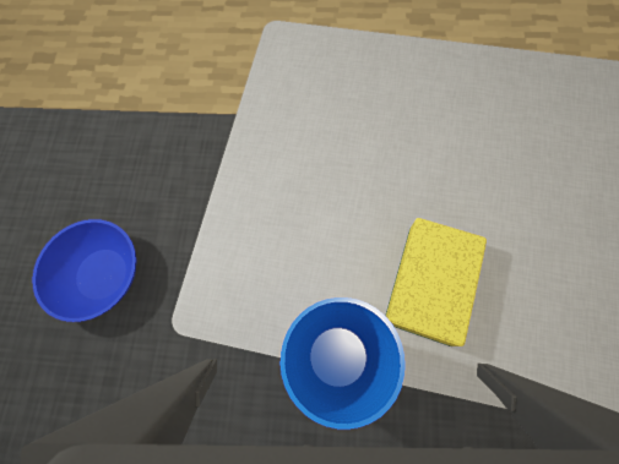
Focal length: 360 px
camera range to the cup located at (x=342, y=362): 0.344 m
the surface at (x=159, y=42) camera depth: 1.662 m
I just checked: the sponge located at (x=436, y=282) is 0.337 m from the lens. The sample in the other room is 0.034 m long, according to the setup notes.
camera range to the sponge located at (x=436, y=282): 0.337 m
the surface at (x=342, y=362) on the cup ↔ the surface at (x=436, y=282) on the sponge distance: 0.118 m
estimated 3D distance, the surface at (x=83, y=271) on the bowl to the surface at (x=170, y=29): 1.677 m
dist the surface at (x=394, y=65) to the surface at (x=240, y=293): 0.336 m
